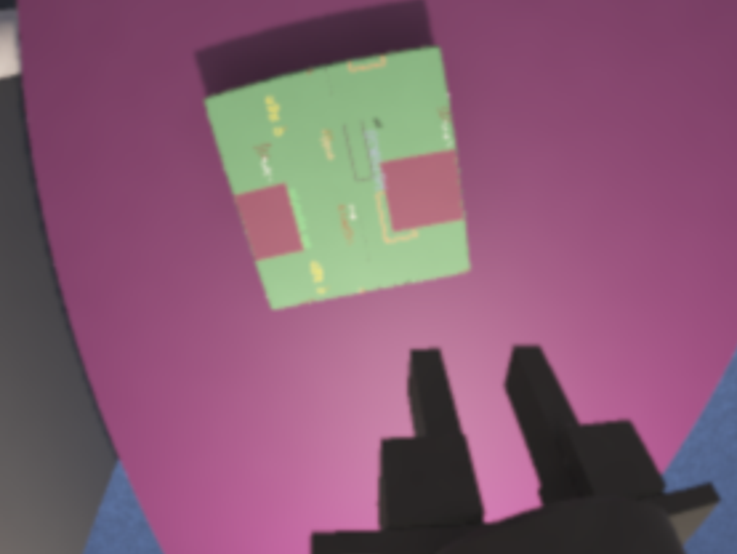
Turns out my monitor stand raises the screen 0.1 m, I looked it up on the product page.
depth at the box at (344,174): 0.31 m
